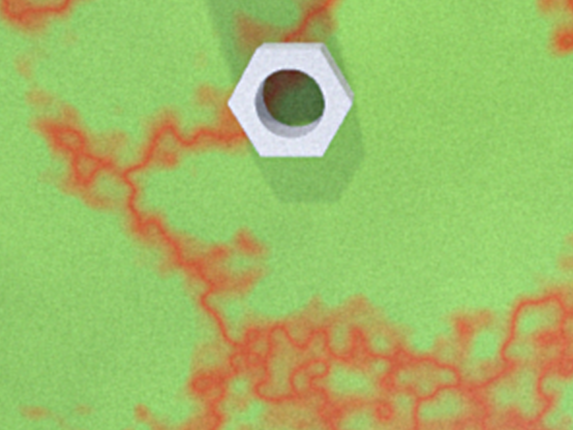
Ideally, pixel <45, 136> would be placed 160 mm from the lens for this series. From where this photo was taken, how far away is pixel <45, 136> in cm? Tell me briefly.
Roughly 18 cm from the viewpoint.
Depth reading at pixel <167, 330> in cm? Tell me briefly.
Around 19 cm.
